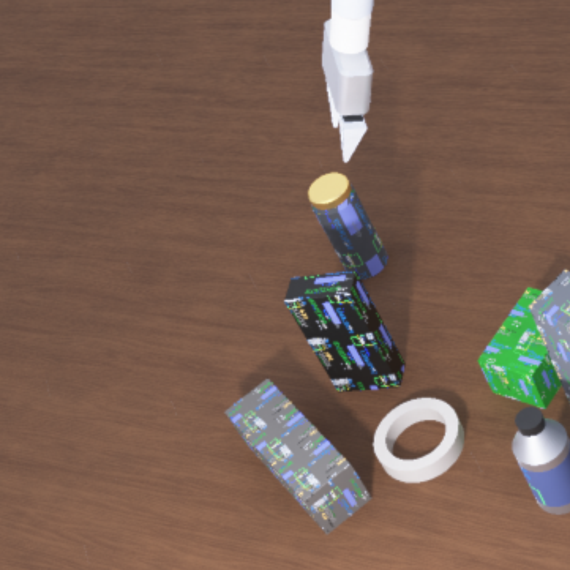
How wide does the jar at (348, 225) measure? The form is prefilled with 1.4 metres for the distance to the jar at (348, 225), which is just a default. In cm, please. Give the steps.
Distance ≈ 193.8 cm
Opposite edges: (327, 236), (366, 216)
Size in pixels = √((366 - 327)² + (236 - 216)²) = 44 px
Focal length ≈ 1500 px
Actual size = distance · size in pixels / focal length = 193.8 · 44 / 1500 = 5.7 cm
